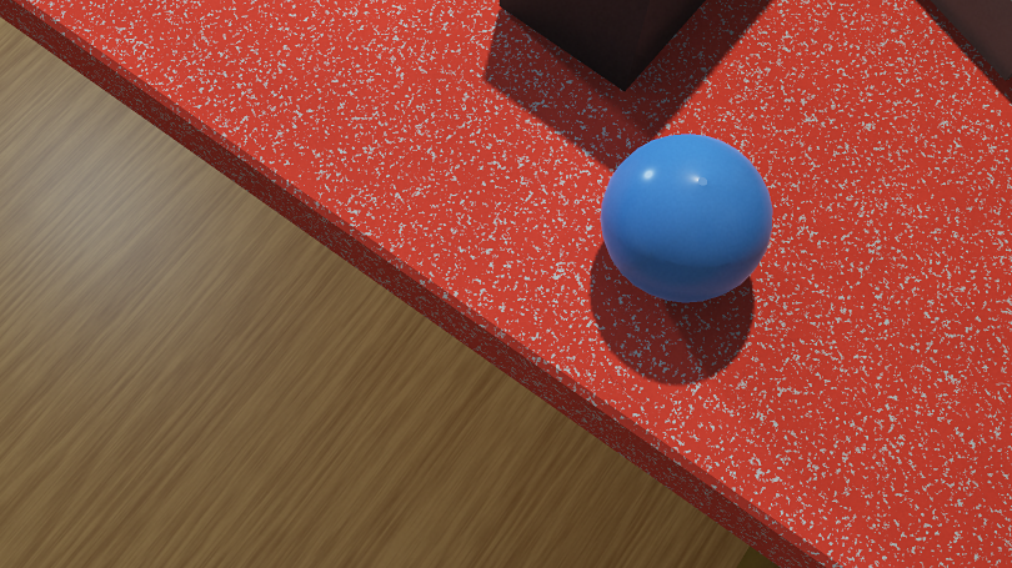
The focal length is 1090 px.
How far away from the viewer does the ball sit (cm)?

25.7

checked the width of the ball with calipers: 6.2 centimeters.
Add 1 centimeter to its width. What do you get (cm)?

7.2

